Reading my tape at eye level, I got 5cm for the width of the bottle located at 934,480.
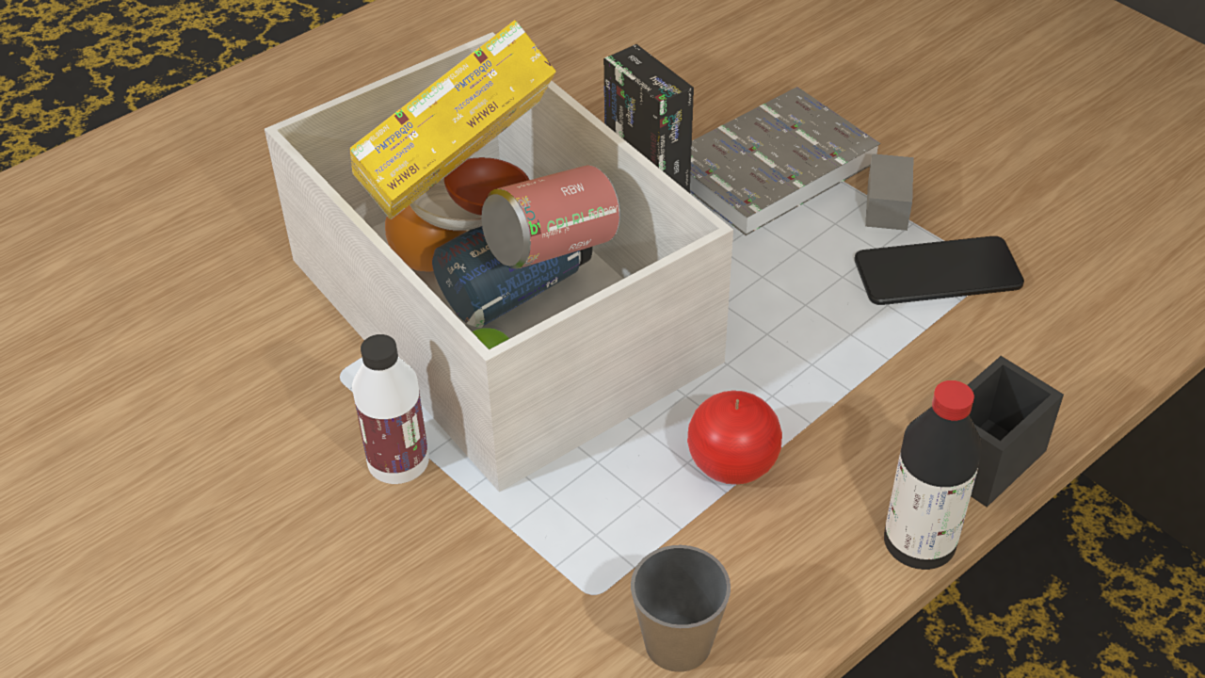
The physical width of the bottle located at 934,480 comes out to 5cm.
